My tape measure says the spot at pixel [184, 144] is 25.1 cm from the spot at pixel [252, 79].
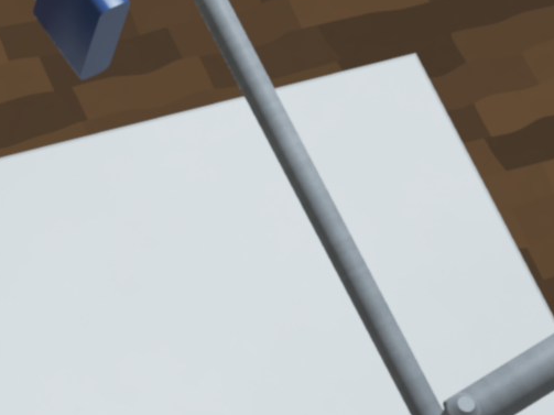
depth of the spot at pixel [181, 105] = 212.6 cm
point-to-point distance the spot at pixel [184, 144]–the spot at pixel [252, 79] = 25.1 cm
